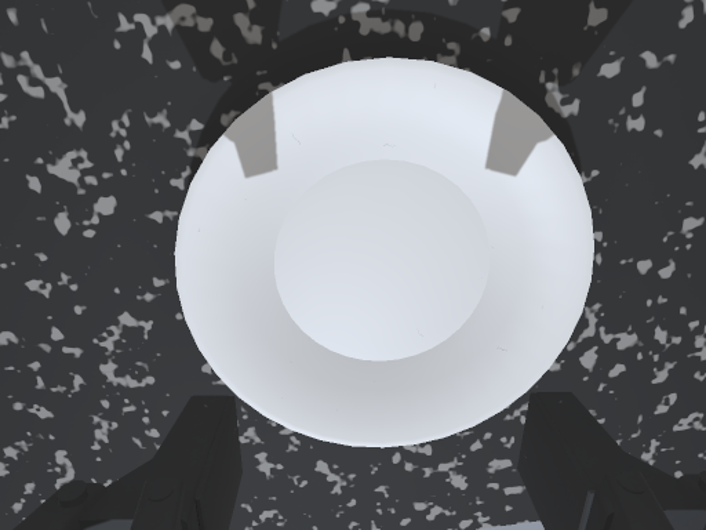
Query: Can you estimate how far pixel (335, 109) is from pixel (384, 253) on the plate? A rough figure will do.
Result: About 0.06 meters
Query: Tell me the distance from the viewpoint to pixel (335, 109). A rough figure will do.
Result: About 0.16 meters
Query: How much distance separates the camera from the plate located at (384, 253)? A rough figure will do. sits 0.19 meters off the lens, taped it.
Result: 0.19 meters
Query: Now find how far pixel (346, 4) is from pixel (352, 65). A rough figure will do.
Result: About 0.03 meters
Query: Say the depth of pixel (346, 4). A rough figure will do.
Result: About 0.16 meters
